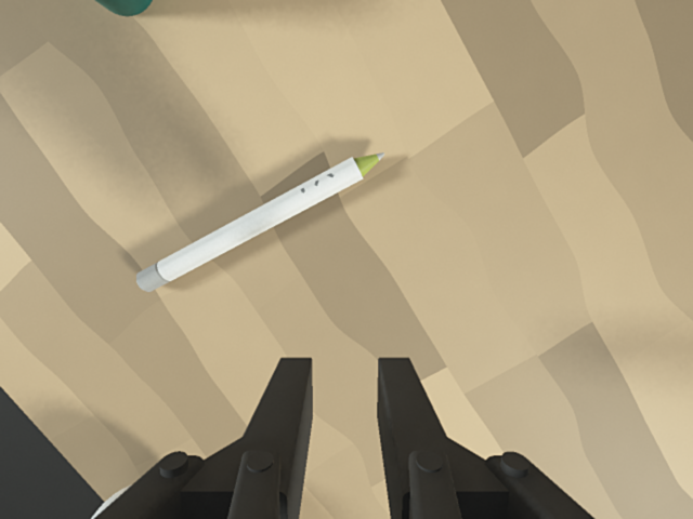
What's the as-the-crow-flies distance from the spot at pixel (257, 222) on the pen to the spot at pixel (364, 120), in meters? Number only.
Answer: 0.059
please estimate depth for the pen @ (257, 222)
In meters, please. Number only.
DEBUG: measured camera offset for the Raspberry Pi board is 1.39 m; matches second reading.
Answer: 0.147
